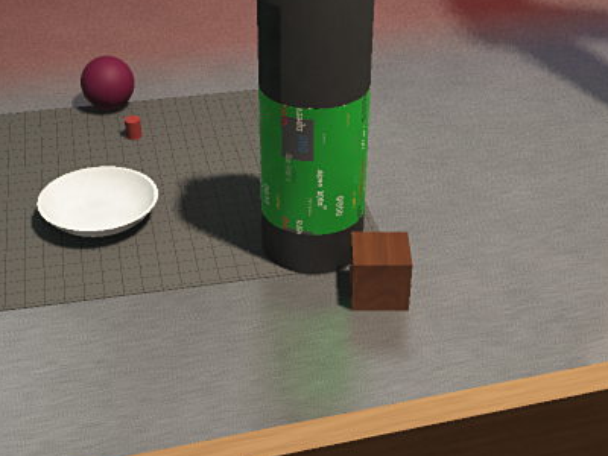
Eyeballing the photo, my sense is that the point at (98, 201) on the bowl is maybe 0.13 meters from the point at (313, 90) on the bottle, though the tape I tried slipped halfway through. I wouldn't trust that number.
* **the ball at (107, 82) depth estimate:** 1.068 meters
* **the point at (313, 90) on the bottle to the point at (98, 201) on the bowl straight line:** 0.278 meters
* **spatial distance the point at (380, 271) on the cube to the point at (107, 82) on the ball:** 0.415 meters
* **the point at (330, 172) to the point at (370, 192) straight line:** 0.168 meters
